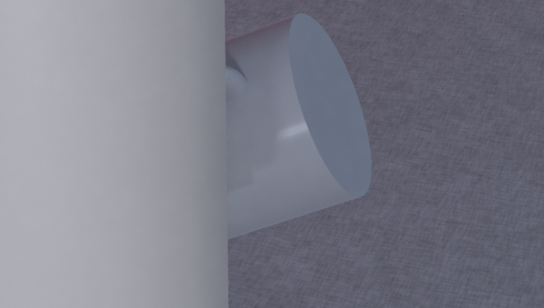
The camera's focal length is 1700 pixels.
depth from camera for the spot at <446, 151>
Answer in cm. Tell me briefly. About 237.1 cm.
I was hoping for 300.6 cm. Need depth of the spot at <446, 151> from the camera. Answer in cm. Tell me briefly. Estimated at 237.1 cm.
